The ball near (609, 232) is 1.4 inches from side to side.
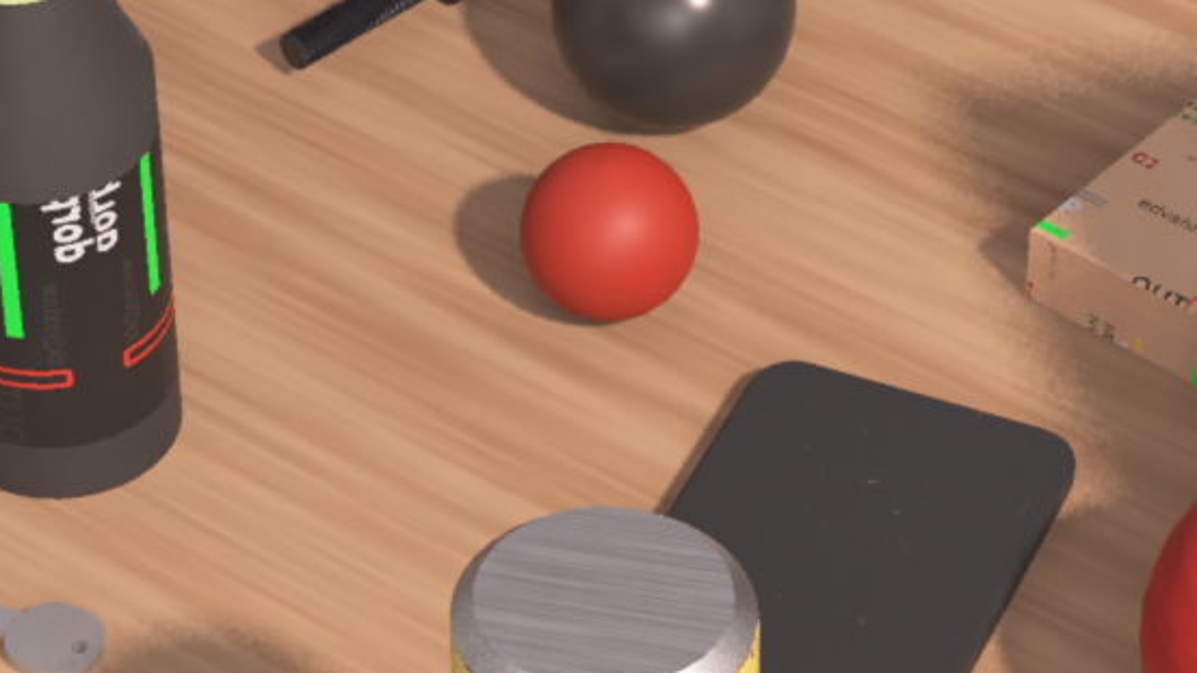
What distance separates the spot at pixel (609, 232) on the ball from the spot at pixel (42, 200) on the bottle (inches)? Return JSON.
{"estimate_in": 4.9}

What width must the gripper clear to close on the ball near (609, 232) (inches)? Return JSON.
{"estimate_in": 1.4}

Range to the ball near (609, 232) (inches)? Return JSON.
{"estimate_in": 39.4}

